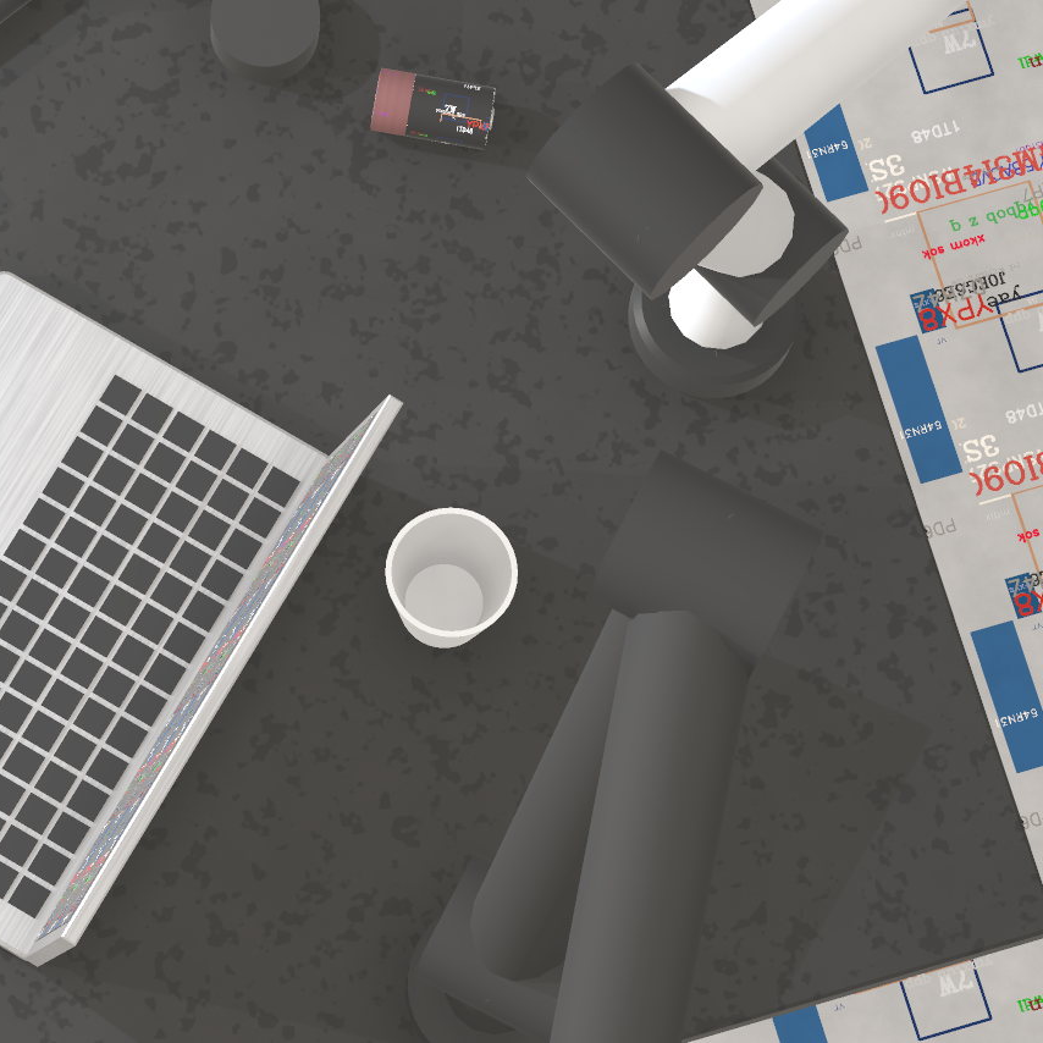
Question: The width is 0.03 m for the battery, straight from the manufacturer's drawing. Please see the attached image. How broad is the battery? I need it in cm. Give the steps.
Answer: Actual span ≈ 3.0 cm, as given
There's nothing to calculate: the width is 3.0 cm.
